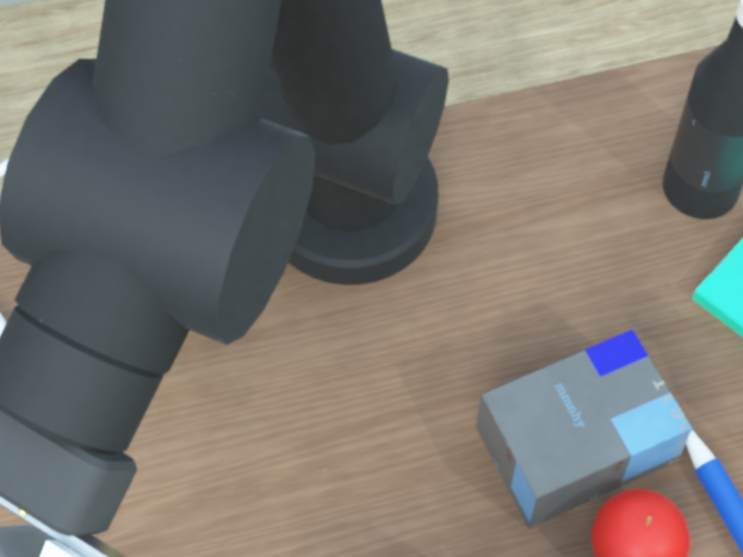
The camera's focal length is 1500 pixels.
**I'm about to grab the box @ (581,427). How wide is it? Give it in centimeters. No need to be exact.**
13

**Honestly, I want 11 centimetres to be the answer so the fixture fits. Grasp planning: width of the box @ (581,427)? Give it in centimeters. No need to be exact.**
13

